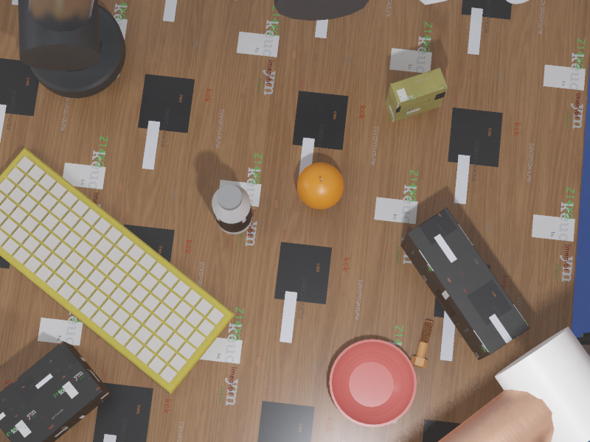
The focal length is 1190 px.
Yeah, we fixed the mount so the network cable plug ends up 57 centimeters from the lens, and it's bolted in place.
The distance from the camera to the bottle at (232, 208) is 145.5 centimeters.
